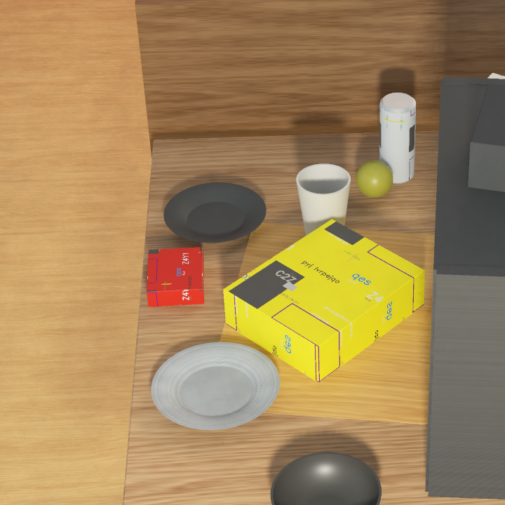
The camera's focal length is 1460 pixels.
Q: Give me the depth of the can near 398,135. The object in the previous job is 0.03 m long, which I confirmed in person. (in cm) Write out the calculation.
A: True span ≈ 5.2 cm
Edge pixels: (379, 138), (414, 138)
Span in pixels = 414 - 379 = 35 px
Distance = focal length · true span / span in pixels = 1460 · 5.2 / 35 = 216.9 cm
